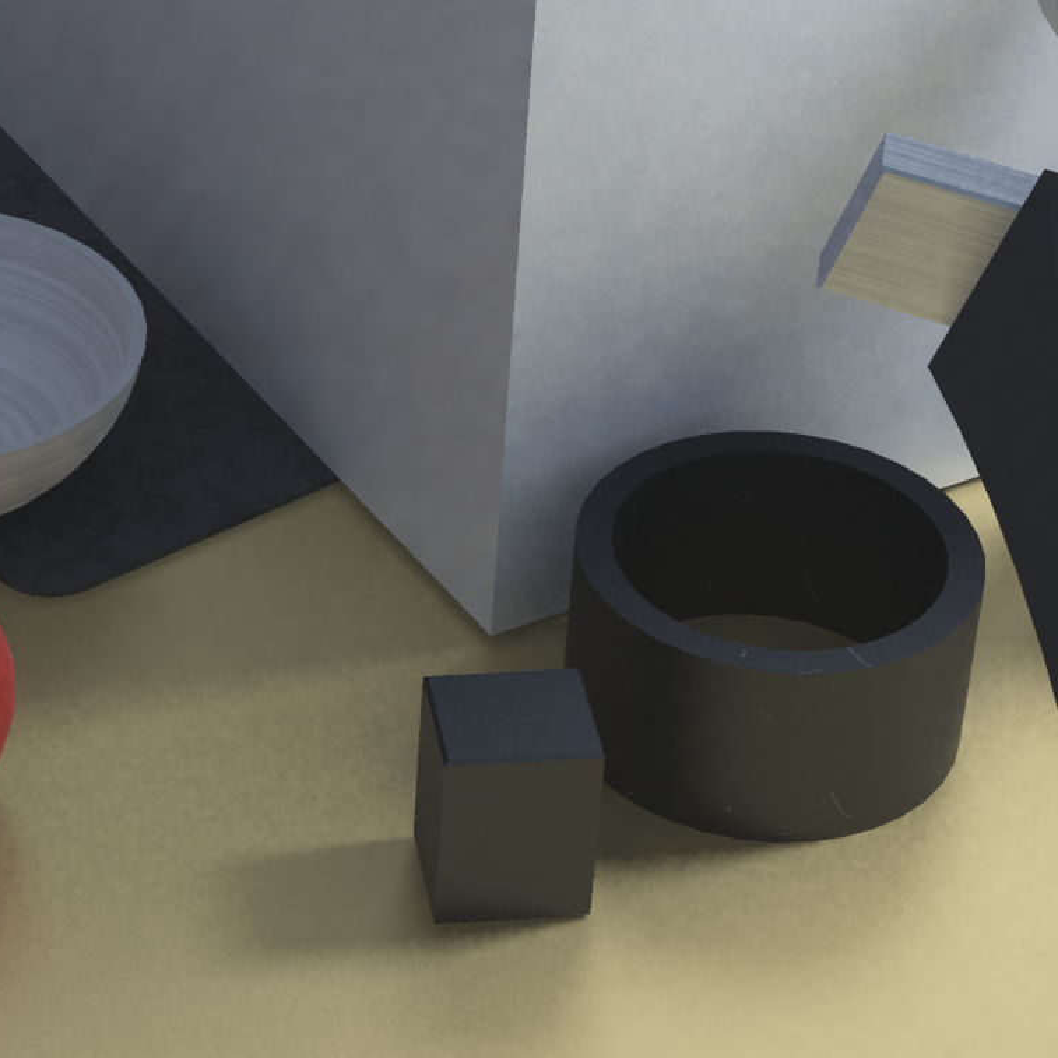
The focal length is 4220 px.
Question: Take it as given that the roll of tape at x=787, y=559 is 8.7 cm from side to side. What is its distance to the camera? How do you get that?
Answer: True span = 8.7 cm (from the question)
Opposite edges: (567, 618), (972, 655)
Span in pixels = √((972 - 567)² + (655 - 618)²) = 407 px
Depth = focal length · true span / span in pixels = 4220 · 8.7 / 407 = 90.2 cm
